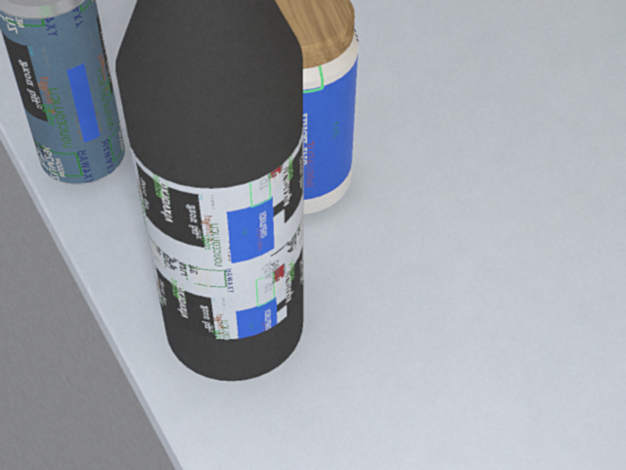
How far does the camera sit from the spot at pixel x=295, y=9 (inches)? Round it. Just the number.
20
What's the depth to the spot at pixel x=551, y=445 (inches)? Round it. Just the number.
19
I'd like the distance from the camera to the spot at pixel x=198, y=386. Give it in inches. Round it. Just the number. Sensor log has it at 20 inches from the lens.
20
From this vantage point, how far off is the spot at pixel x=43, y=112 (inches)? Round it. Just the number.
22
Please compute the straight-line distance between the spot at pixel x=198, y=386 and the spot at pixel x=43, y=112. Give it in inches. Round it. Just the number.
7
